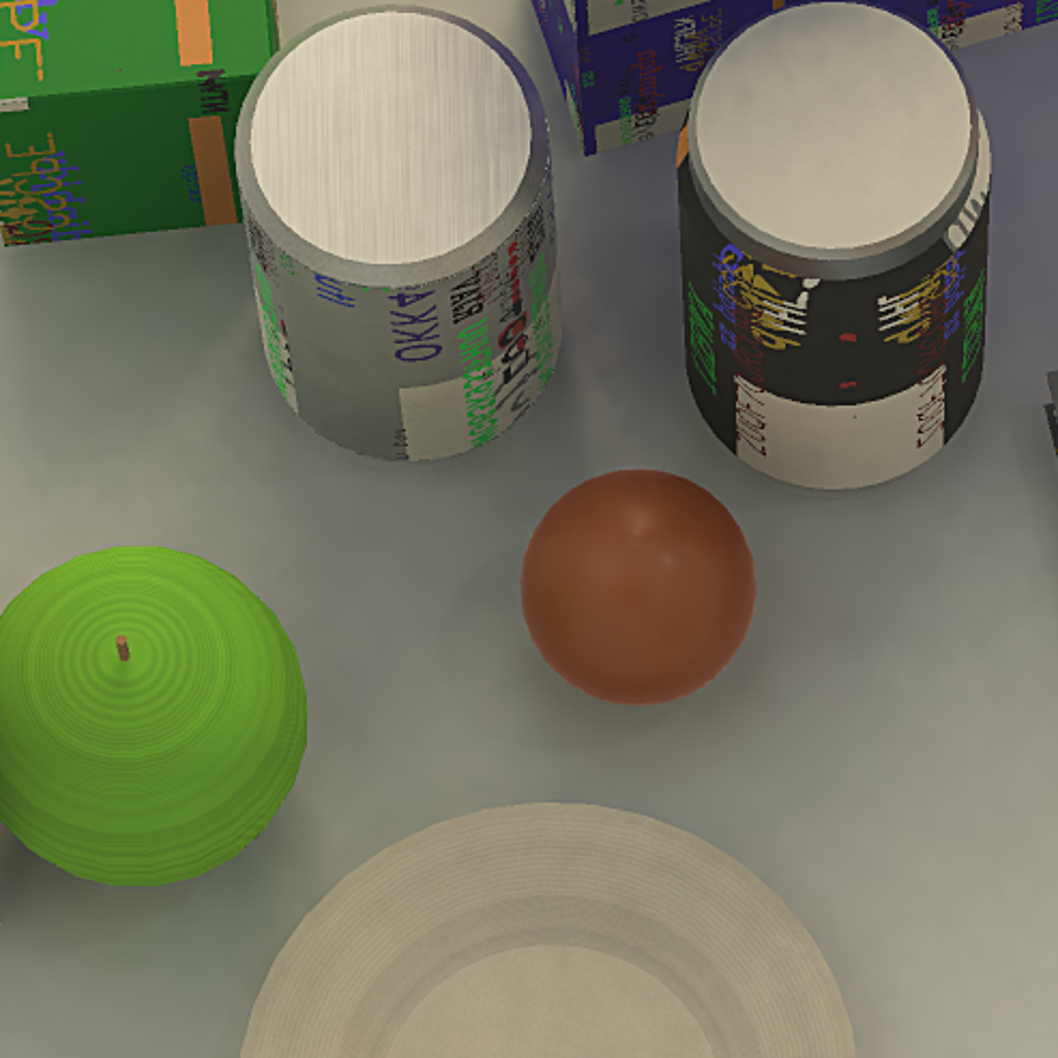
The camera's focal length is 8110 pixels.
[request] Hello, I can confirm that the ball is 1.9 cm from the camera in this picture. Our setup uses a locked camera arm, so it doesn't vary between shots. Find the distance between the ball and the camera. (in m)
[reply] Roughly 1.91 meters. The 1.9 cm figure must have the wrong number or unit.
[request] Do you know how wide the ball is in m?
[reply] Approximately 0.06 meters
